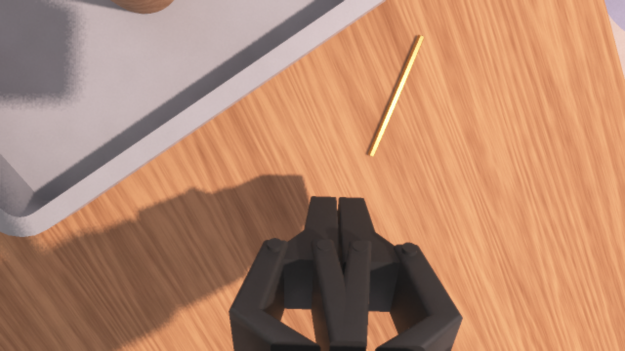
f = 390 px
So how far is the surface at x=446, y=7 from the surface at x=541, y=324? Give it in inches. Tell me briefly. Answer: roughly 6.7 inches
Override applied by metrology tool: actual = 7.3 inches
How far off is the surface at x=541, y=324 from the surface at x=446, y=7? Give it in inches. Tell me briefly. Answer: 7.3 inches, as you mentioned.
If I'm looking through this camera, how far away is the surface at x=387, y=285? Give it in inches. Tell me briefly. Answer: 5.3 inches from the camera.
